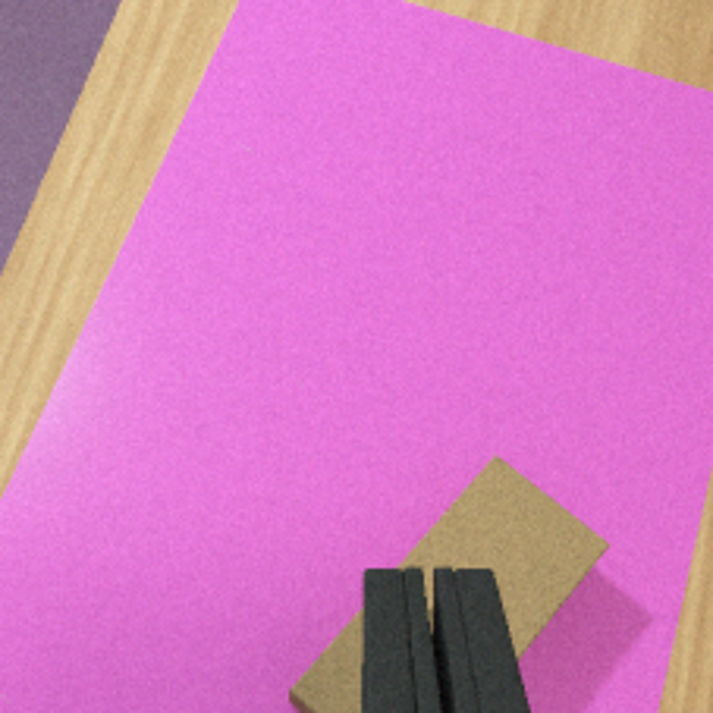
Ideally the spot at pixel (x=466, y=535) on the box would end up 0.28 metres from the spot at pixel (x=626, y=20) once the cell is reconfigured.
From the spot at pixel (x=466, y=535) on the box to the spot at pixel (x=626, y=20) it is 0.29 metres.
